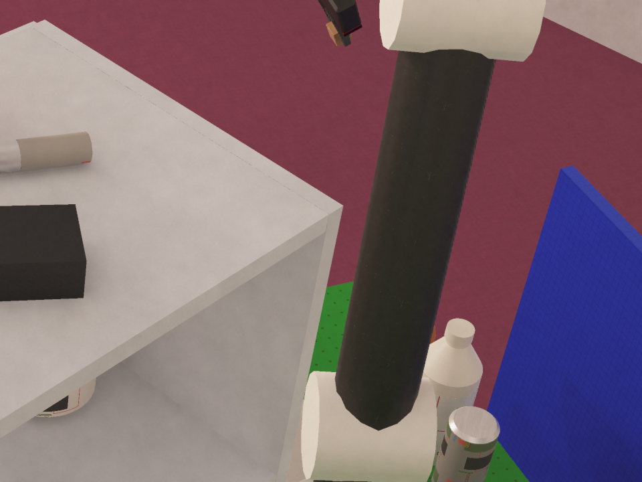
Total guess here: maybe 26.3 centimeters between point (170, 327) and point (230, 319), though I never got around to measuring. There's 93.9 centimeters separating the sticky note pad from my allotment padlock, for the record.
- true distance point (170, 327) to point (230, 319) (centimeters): 18.3
